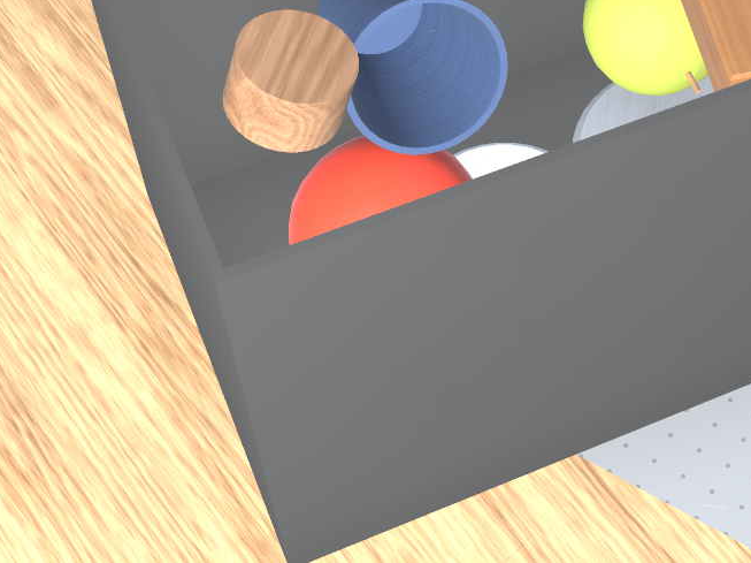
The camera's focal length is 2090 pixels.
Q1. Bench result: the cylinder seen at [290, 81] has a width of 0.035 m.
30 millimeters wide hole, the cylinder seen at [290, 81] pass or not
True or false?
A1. false

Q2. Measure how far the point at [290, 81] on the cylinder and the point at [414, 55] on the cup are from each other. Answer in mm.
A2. approx. 93 millimeters

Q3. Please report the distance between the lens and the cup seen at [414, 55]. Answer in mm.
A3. approx. 687 millimeters

